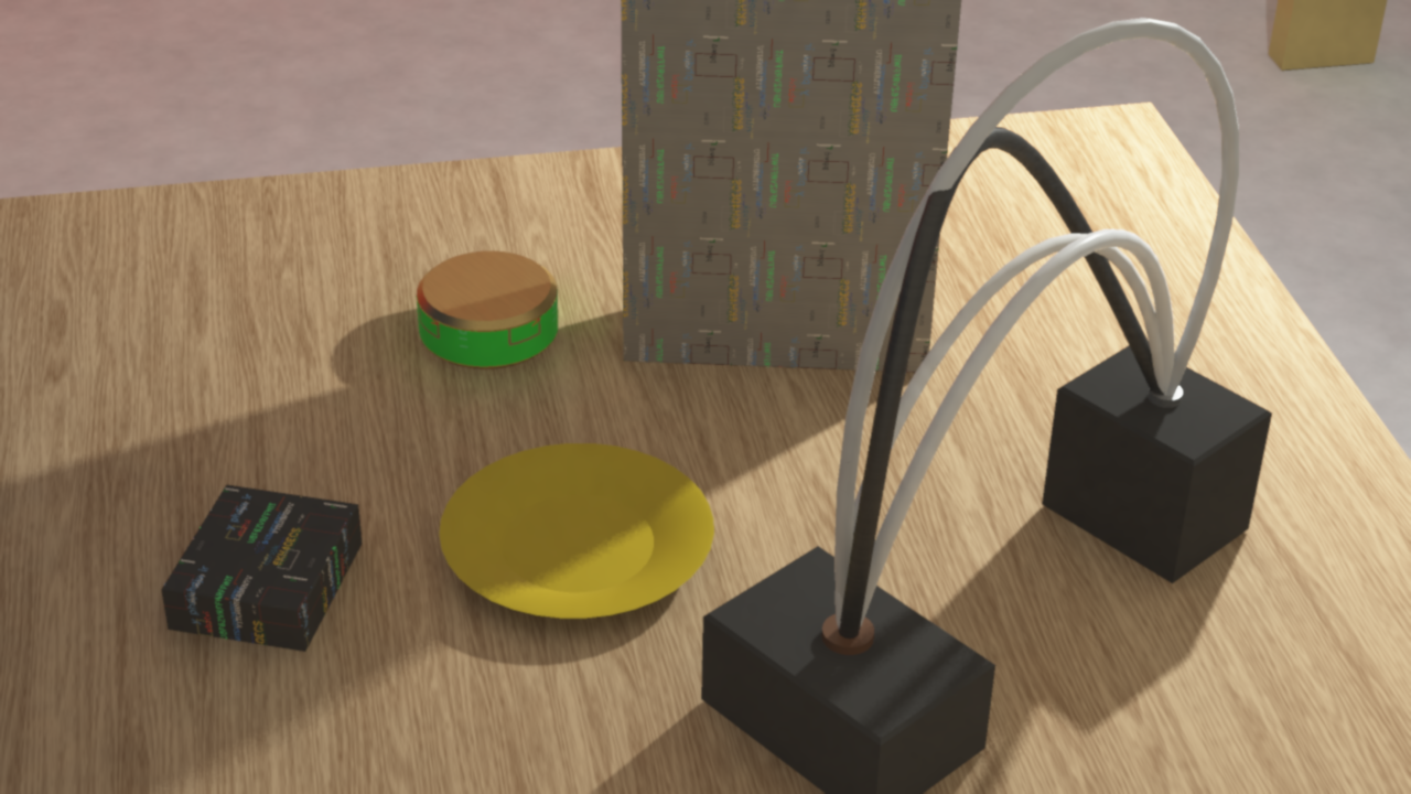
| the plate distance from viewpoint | 122.3 cm. |
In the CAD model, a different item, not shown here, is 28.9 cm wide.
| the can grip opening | 8.3 cm. |
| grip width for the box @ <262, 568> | 8.3 cm. |
